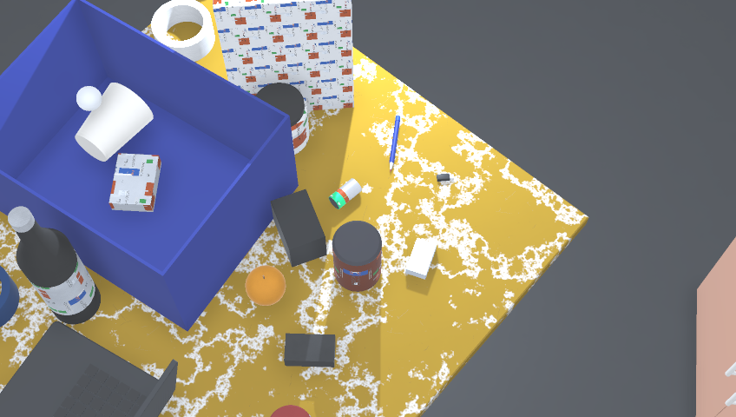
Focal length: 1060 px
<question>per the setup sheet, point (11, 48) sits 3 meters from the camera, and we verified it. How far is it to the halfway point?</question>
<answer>1.5 meters</answer>
